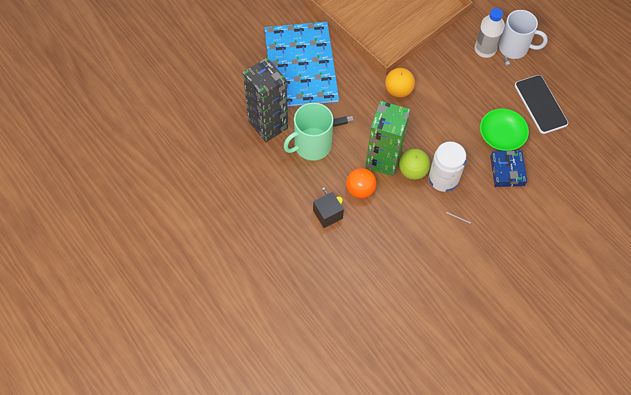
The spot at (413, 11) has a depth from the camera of 8 ft.
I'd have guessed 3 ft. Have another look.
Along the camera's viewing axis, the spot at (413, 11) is 8 ft out.
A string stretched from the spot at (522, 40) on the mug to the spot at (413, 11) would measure 1 ft.
